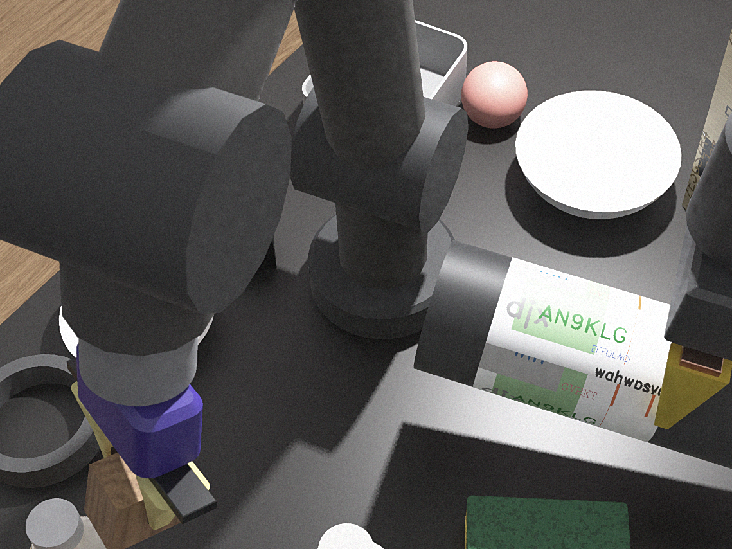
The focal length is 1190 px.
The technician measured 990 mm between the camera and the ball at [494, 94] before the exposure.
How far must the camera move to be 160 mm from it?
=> 830 mm.
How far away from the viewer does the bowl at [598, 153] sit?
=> 1006 mm.
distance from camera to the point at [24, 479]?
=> 830 mm.
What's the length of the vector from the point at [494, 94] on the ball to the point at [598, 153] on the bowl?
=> 103 mm.
